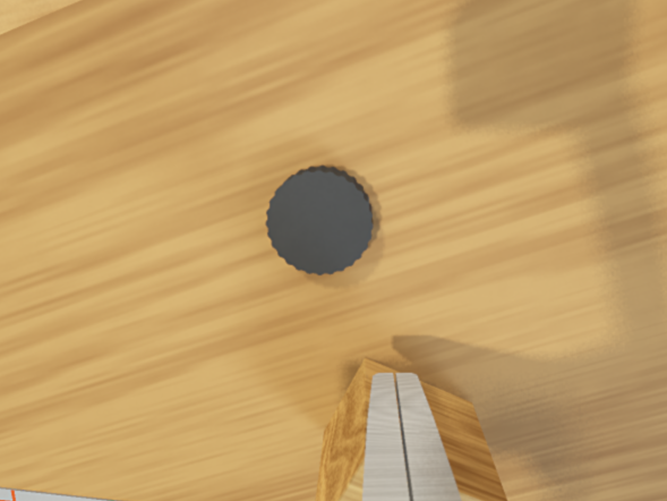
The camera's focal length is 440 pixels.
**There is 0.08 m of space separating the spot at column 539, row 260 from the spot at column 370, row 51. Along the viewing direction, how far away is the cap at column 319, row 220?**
roughly 0.125 m

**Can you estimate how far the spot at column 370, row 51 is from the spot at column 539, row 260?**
0.08 m

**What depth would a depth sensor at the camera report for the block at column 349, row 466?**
roughly 0.115 m

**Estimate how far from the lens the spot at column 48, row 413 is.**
roughly 0.166 m

